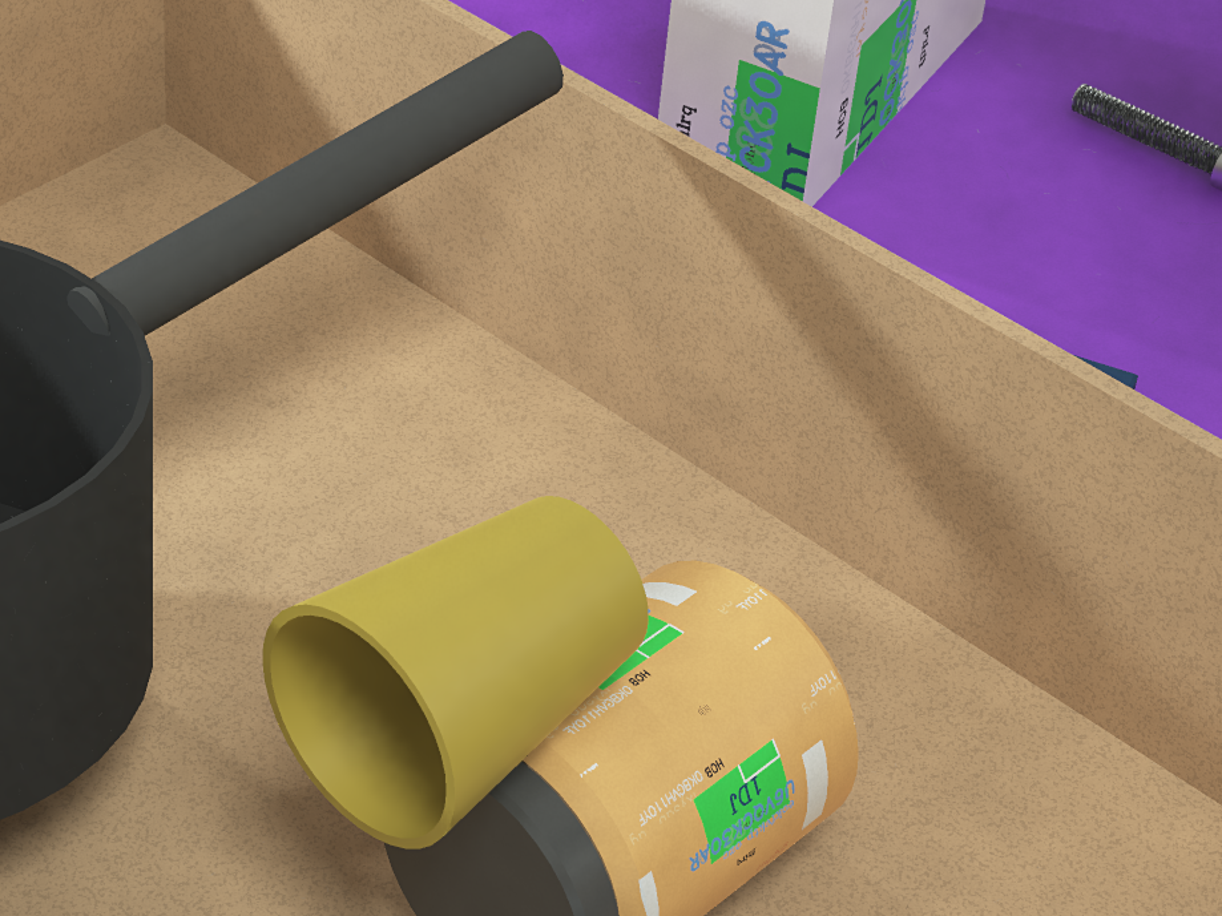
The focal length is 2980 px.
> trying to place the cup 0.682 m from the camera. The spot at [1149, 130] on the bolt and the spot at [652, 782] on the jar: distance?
0.473 m.
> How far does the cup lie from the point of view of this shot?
0.726 m.
